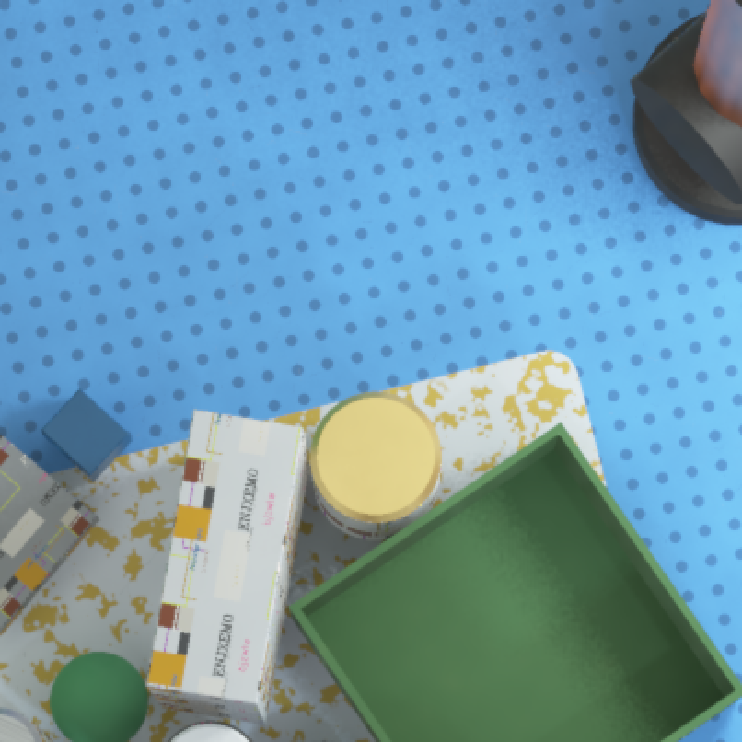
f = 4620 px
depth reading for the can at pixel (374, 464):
2.58 meters
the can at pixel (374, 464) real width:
0.07 meters
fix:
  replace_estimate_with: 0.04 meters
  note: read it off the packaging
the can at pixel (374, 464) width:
0.04 meters
